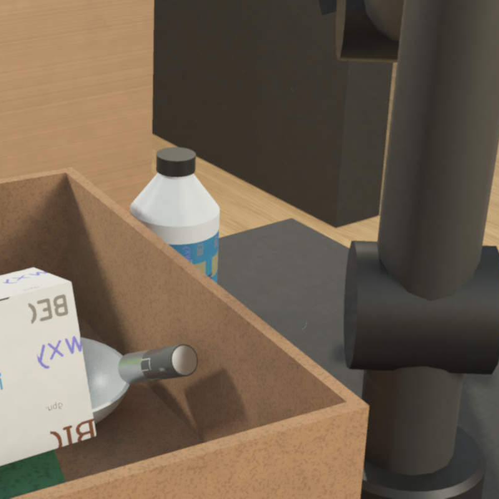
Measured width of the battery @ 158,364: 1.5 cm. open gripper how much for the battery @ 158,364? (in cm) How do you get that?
True span = 1.5 cm (from the question)
There's nothing to calculate: the width is 1.5 cm.
